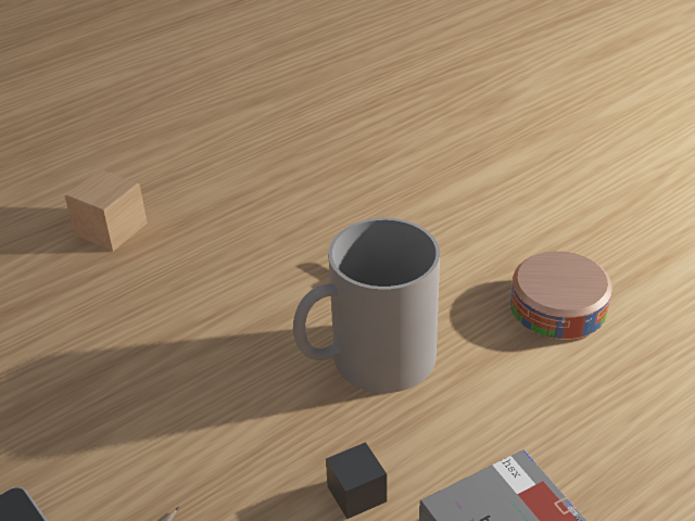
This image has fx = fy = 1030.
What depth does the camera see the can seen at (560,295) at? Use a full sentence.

Measured from the camera, the can seen at (560,295) is 87 centimetres away.

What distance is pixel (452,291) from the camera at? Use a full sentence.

Pixel (452,291) has a depth from the camera of 93 centimetres.

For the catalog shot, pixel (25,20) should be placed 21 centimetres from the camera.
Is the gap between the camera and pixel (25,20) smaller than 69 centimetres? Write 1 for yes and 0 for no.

0

